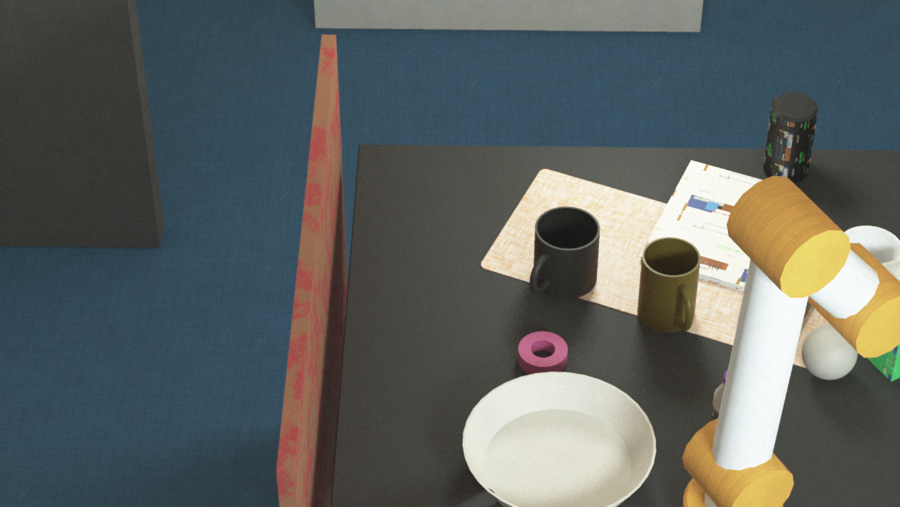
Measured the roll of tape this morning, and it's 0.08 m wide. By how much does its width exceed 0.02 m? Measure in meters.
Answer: 0.06
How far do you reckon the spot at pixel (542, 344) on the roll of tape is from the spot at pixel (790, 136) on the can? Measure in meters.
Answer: 0.62
